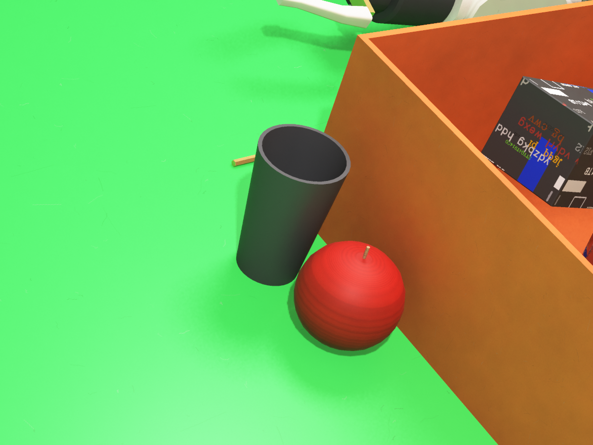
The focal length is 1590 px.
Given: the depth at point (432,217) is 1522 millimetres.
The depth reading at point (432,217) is 1522 millimetres.
